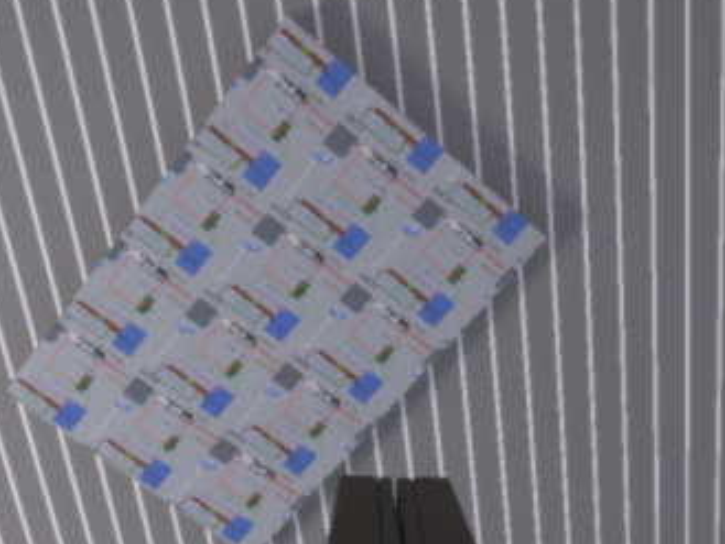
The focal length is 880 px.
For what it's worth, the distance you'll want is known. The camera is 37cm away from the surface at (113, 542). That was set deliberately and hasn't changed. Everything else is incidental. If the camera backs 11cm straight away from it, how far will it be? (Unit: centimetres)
48cm
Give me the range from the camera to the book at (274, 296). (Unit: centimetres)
~33.4cm
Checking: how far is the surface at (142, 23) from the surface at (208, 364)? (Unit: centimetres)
~12.7cm
